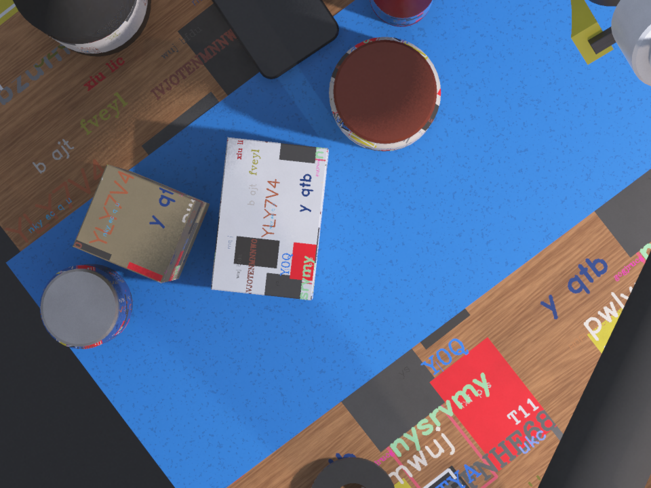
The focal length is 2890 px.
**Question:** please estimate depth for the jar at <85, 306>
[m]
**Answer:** 2.23 meters.

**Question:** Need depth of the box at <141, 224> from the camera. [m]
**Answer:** 2.13 meters.

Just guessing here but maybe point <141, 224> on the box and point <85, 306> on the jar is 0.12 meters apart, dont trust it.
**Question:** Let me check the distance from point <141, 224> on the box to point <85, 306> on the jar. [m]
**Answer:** 0.13 meters.

